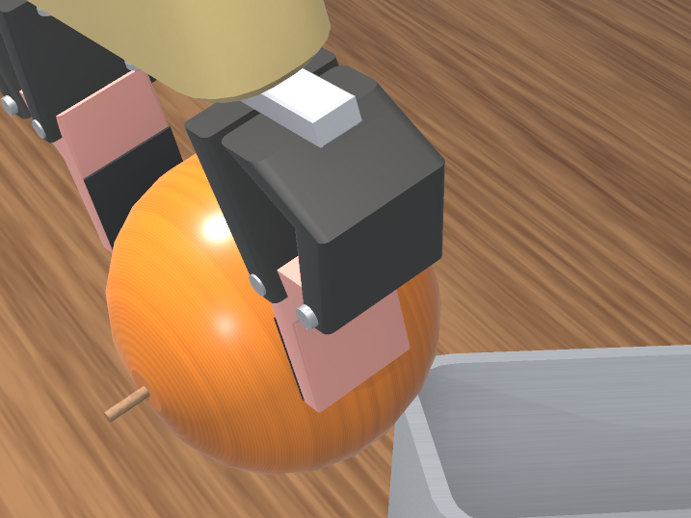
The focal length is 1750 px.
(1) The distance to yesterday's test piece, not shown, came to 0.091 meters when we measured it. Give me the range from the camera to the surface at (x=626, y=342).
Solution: About 0.674 meters.
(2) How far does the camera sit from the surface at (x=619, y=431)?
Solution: Its depth is about 0.557 meters.
